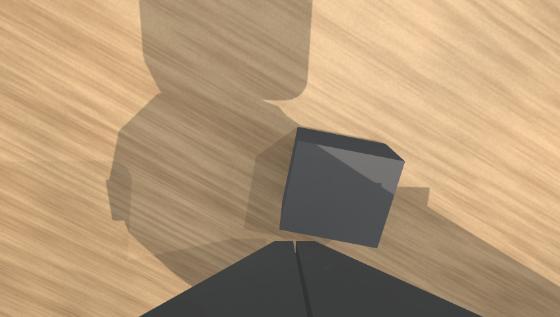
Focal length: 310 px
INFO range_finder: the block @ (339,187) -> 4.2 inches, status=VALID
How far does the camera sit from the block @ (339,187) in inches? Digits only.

4.2

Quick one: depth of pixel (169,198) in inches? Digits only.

5.4

